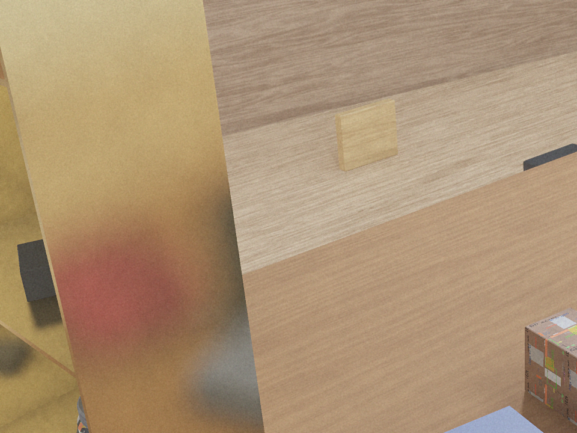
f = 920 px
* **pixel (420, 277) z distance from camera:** 49.7 inches
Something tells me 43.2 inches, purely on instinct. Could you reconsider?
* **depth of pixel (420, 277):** 49.7 inches
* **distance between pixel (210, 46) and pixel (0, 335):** 127.3 inches
